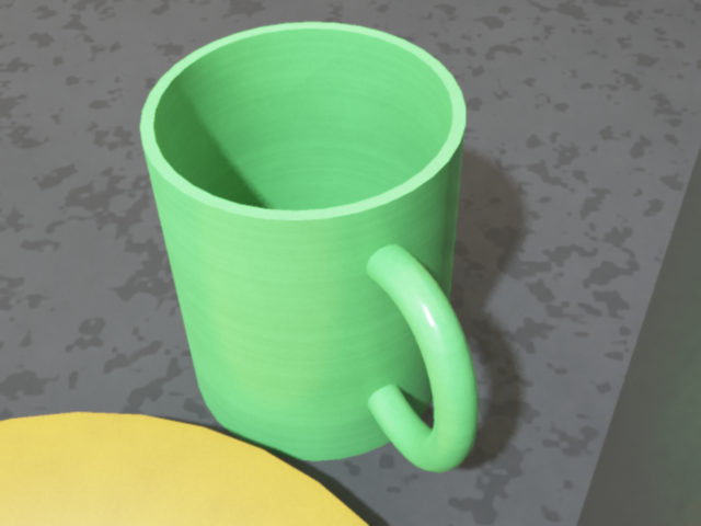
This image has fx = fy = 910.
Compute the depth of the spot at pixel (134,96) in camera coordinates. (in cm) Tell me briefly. 39 cm, roughly.
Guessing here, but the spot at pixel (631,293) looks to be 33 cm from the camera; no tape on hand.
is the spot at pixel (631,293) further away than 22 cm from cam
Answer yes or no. yes
